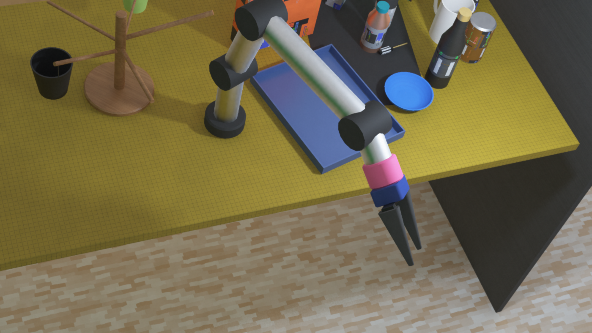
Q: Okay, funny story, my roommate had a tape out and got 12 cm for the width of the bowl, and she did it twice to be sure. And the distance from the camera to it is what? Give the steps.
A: Physical size ~ 12.0 cm (from the question)
Edges: (385, 82), (431, 100)
Size in pixels = sqrt((431 - 385)**2 + (100 - 82)**2) = 49 px
Focal length ~ 950 px
Depth = focal length * physical size / size in pixels = 950 * 12.0 / 49 = 232.7 cm
